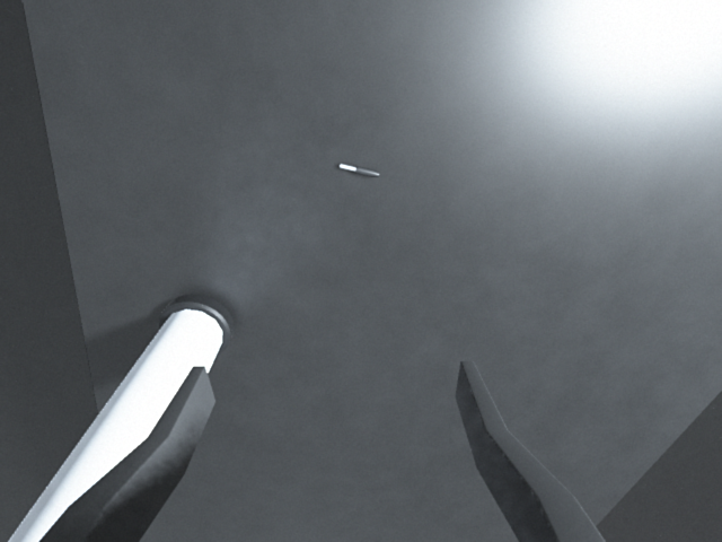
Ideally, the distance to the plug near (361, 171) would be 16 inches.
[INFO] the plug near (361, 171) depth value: 15.1 inches
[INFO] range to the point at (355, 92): 14 inches
